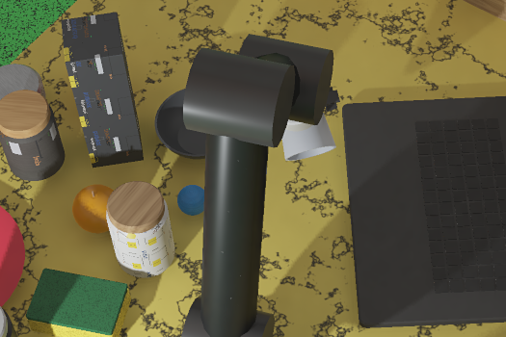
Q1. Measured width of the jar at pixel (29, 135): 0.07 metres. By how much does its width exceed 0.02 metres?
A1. That comes to 0.05 metres.

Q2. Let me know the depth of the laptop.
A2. It's 1.52 metres away.

